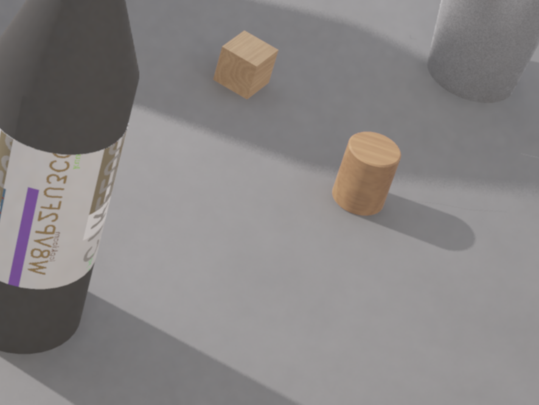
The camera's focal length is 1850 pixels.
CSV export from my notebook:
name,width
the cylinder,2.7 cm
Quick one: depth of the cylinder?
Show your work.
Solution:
Real span ~ 2.7 cm, as given
Edges: (340, 164), (391, 182)
Span in the image = sqrt((391 - 340)**2 + (182 - 164)**2) = 54 px
Distance = focal length * real span / span in the image = 1850 * 2.7 / 54 = 92.5 cm
